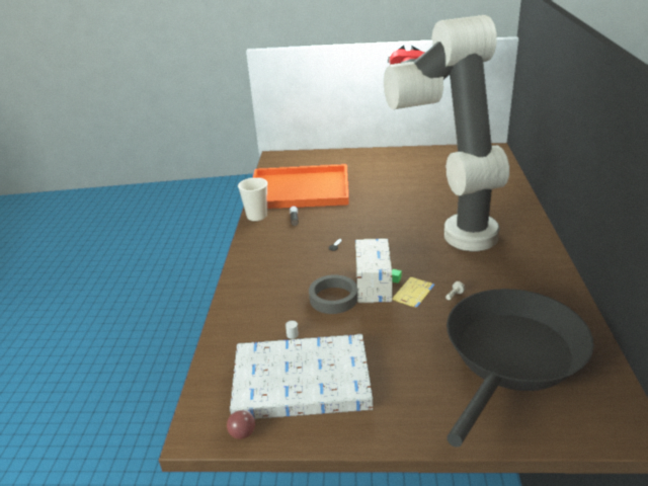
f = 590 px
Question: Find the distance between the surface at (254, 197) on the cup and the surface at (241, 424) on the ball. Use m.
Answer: around 0.673 meters

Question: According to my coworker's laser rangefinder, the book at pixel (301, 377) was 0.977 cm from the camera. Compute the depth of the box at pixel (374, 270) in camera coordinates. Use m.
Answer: around 1.14 meters

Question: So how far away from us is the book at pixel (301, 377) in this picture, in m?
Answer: Roughly 0.977 meters. The 0.977 cm figure must have the wrong number or unit.

